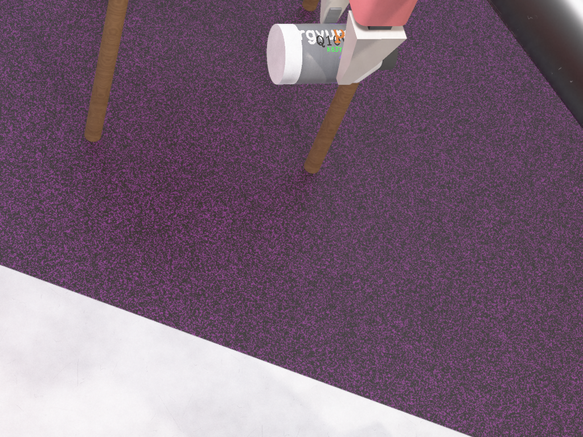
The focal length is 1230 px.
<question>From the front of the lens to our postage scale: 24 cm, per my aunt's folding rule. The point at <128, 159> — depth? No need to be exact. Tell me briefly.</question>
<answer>Roughly 206 cm.</answer>
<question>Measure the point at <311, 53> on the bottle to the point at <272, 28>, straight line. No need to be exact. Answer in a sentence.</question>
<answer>My estimate is 5 cm.</answer>
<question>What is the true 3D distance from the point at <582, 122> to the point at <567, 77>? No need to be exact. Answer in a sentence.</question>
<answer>My estimate is 3 cm.</answer>
